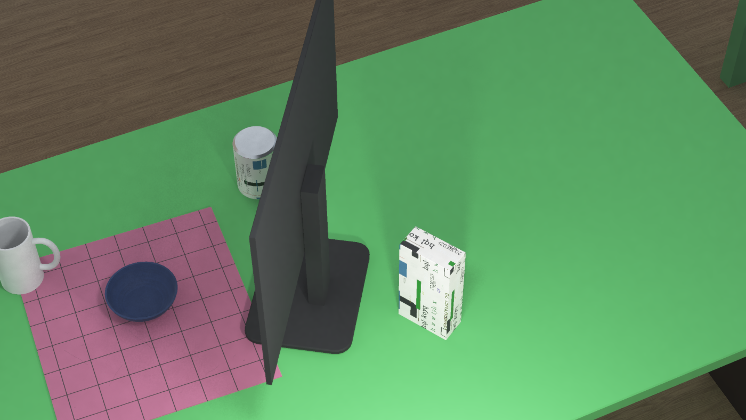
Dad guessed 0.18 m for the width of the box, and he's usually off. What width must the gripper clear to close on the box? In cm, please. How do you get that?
Distance from the camera ≈ 211.1 cm
Opposite edges: (399, 281), (463, 285)
Span in pixels = sqrt((463 - 399)^2 + (285 - 281)^2) = 64 px
Focal length ≈ 1390 px
Real span = distance from the camera * span in pixels / focal length = 211.1 * 64 / 1390 = 9.7 cm
